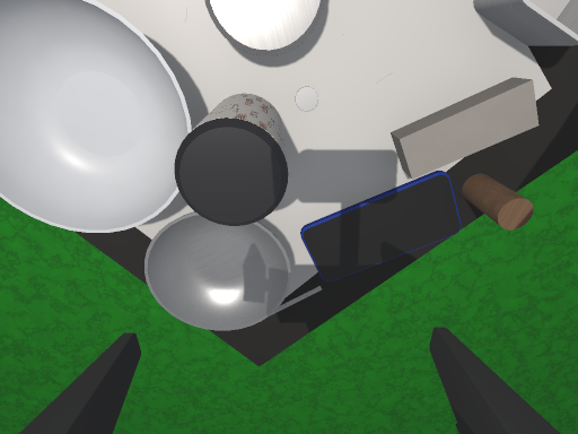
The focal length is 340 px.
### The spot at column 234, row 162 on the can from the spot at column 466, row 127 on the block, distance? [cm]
approx. 20.6 centimetres

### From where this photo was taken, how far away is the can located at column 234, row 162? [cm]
approx. 19.3 centimetres

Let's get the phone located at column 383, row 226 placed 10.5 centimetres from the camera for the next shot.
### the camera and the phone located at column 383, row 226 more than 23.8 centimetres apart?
yes

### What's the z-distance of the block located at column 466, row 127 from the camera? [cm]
approx. 28.5 centimetres

